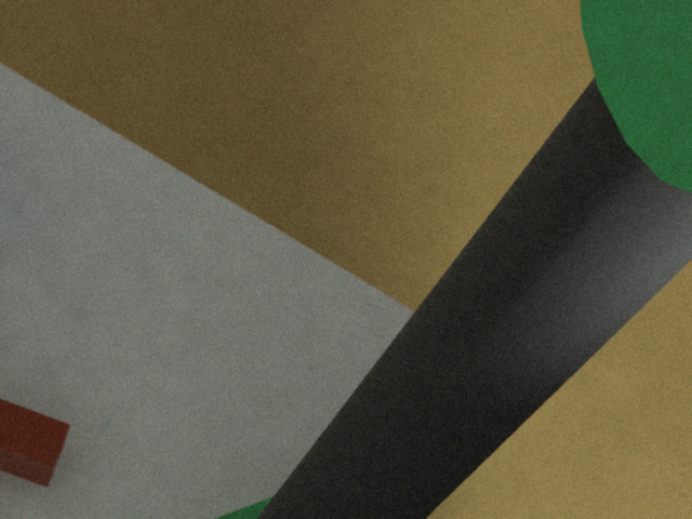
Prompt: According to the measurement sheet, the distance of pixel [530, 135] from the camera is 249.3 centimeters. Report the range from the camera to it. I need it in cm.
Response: Depth: 249.3 centimeters.

